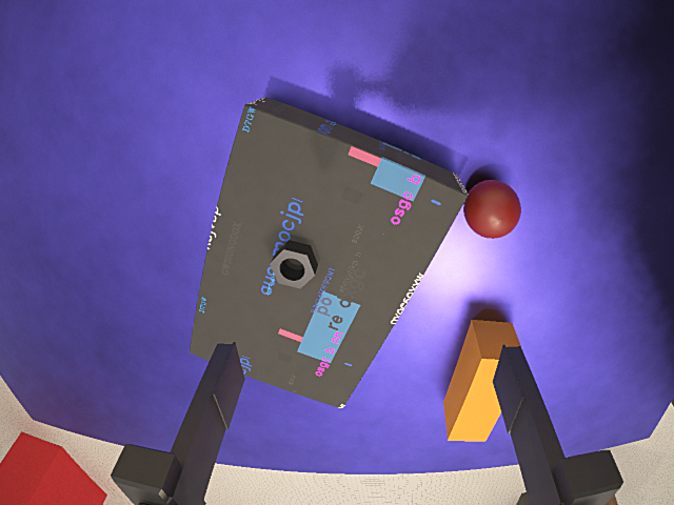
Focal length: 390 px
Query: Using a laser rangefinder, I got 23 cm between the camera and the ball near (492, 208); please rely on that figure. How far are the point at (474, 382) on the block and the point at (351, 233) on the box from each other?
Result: 15.9 cm
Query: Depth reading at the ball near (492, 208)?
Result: 23 cm
